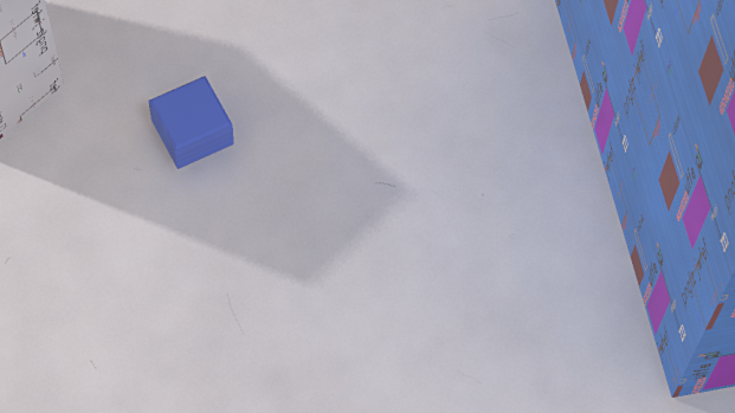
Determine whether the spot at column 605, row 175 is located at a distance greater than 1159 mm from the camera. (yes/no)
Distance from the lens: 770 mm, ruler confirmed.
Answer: No.
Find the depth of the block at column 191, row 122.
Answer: 753 mm.
